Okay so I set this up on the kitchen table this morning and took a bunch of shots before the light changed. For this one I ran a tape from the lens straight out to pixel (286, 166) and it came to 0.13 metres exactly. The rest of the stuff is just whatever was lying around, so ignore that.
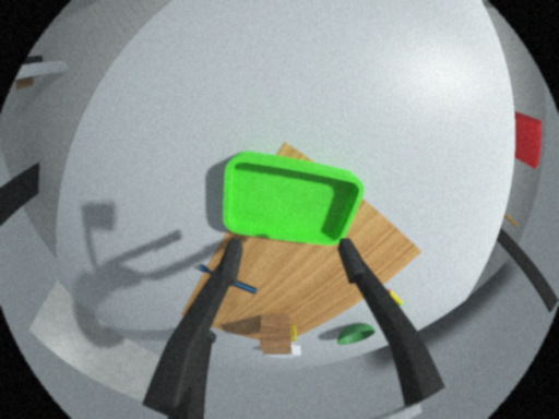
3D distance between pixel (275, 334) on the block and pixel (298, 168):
0.25 metres
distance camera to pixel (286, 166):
0.13 metres
